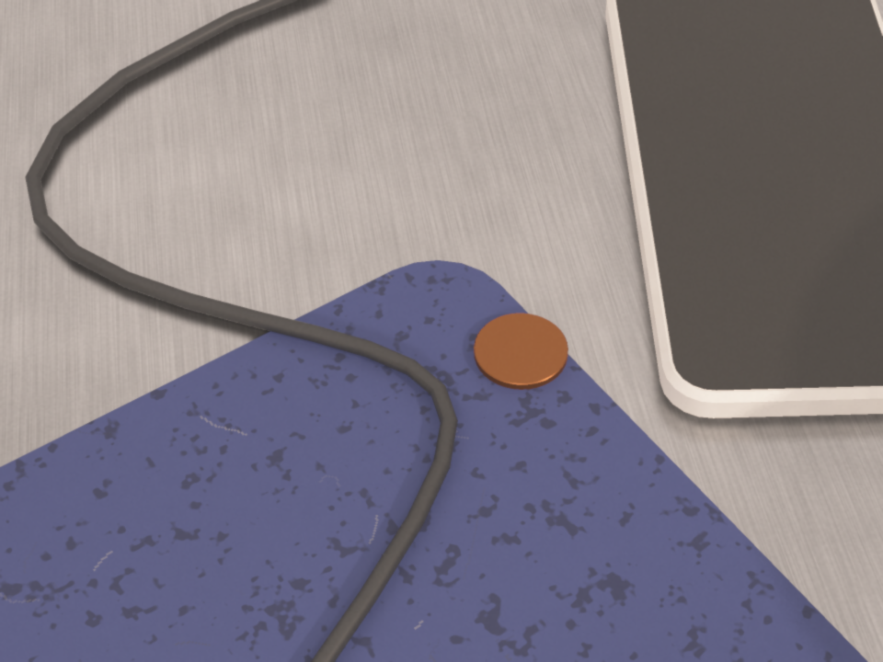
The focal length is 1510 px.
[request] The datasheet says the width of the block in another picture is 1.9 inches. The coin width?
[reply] 0.8 inches
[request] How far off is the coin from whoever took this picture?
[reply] 12.6 inches
